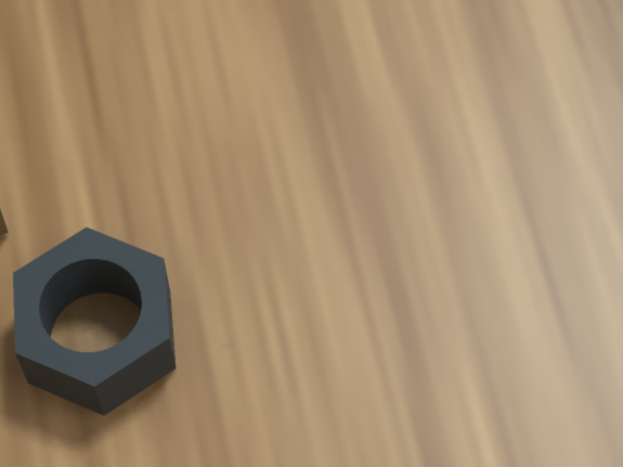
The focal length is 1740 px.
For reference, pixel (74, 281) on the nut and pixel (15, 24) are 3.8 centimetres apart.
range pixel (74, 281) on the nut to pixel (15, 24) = 3.8 centimetres
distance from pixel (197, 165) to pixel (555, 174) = 4.1 centimetres
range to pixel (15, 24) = 20.9 centimetres
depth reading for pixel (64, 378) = 18 centimetres
